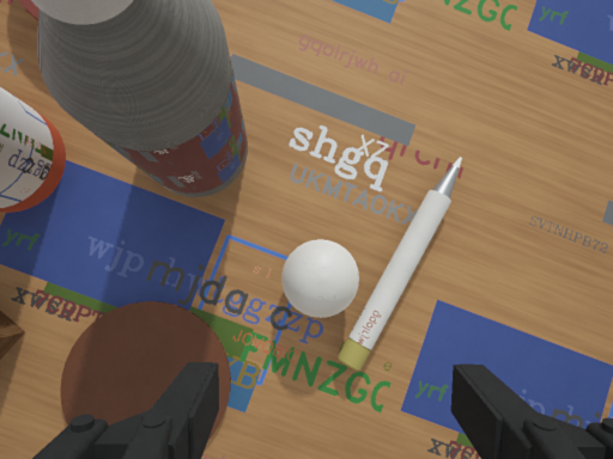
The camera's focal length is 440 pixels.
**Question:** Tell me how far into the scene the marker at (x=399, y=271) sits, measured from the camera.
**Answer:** ~254 mm.

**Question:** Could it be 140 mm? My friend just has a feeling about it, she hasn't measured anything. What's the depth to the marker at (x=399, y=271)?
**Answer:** ~254 mm.

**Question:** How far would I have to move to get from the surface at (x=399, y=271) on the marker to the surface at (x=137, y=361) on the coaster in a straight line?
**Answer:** ~158 mm.

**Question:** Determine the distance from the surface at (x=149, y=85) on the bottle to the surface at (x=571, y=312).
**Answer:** ~273 mm.

